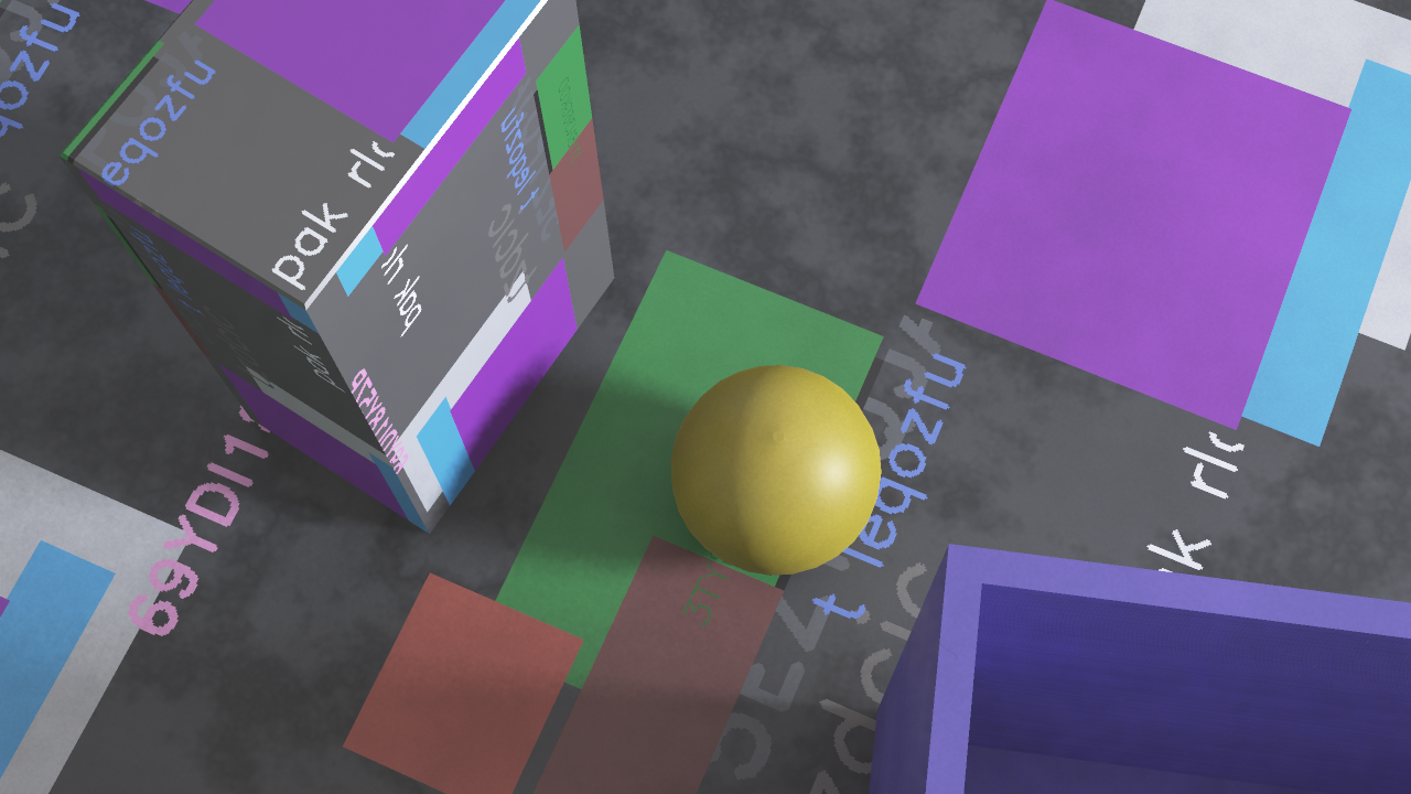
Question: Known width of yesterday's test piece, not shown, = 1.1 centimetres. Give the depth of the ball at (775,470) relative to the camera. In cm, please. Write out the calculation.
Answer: Actual span: about 5.5 cm
Edge pixels: (701, 544), (849, 397)
Apparent span = sqrt((849 - 701)^2 + (544 - 397)^2) = 209 px
Focal length: about 1840 px
Distance from the camera = focal length * actual span / apparent span = 1840 * 5.5 / 209 = 48.4 cm
